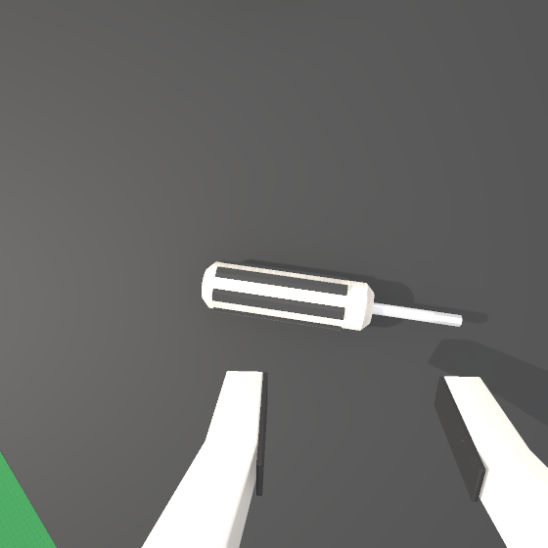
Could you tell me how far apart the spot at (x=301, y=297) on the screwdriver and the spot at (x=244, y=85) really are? 9 cm
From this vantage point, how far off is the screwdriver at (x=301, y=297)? 17.7 cm
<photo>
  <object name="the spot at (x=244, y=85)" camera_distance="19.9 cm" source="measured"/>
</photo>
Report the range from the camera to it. 19.9 cm
